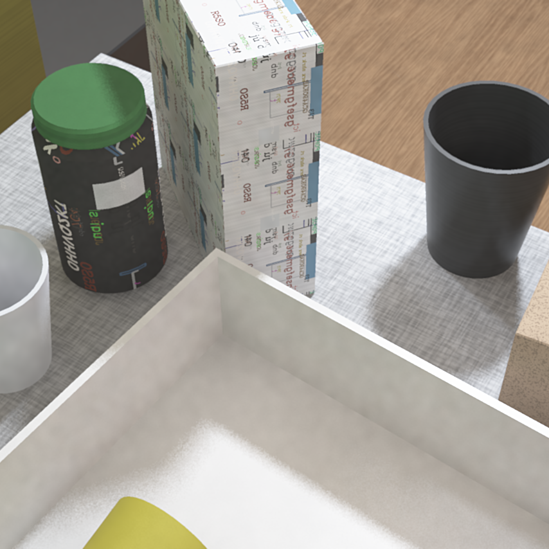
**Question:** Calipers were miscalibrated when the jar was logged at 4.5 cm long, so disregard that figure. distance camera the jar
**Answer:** 60.7 cm

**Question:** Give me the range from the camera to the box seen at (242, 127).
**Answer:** 56.6 cm

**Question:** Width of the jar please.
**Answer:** 6.9 cm

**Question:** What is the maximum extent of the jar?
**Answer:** 14.8 cm

